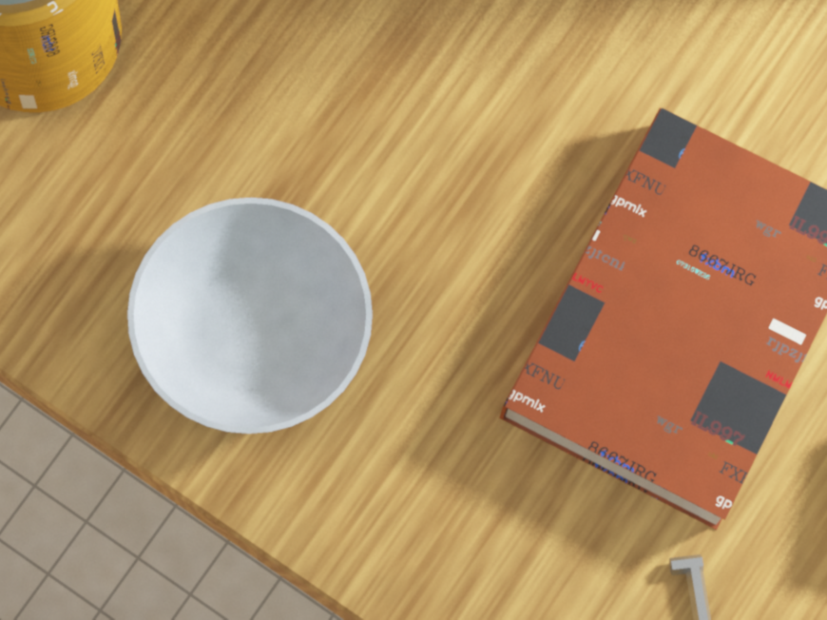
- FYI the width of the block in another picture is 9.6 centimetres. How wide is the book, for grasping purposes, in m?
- Looks like 0.12 meters.
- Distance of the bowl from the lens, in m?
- Roughly 1.31 meters.
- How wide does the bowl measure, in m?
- Looks like 0.12 meters.
